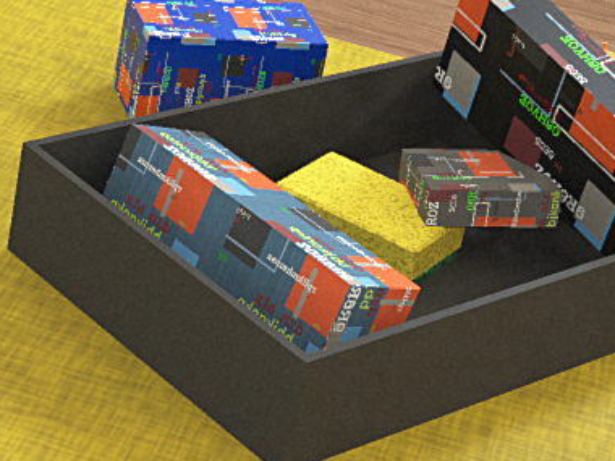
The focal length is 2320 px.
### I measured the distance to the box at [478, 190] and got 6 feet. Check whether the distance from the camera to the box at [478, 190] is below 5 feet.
No

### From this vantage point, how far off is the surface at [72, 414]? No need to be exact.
About 5 feet

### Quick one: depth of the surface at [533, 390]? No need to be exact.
About 6 feet

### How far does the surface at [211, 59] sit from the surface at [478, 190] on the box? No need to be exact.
About 1 foot

